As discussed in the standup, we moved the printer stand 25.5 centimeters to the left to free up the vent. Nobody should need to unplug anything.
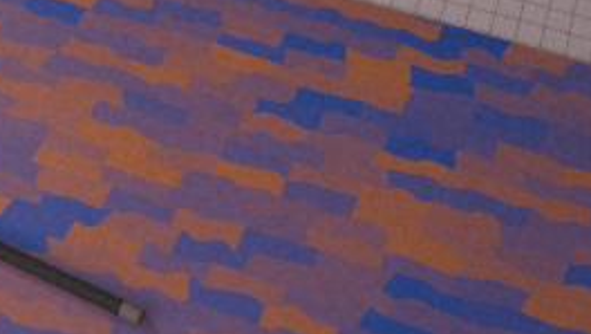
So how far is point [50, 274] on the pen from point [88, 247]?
2.6 centimeters.
